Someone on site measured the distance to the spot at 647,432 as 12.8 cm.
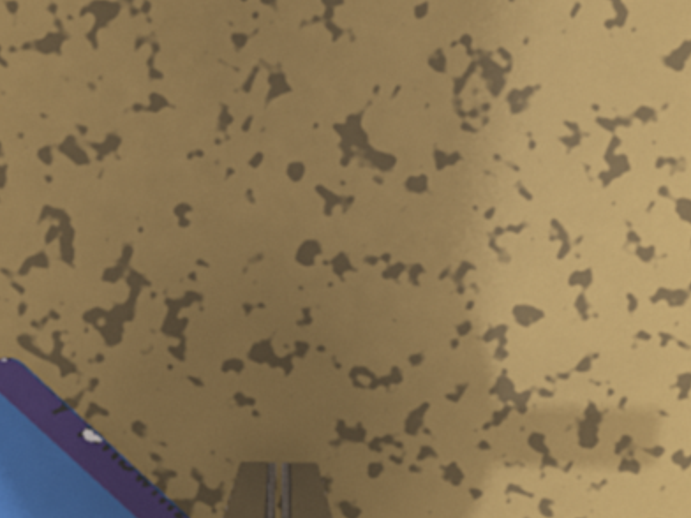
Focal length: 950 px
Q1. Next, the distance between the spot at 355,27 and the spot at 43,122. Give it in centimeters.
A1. Roughly 4 cm

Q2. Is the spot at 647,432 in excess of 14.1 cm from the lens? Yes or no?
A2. No

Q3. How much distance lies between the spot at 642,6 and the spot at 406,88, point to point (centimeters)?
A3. Roughly 3 cm

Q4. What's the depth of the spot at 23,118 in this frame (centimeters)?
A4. Roughly 11.5 cm

